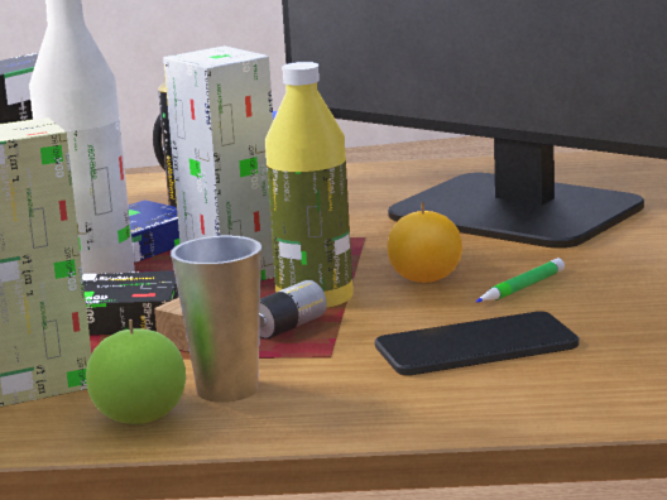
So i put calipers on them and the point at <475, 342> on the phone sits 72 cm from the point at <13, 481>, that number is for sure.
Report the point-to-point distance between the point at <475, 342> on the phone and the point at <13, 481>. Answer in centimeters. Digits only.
72
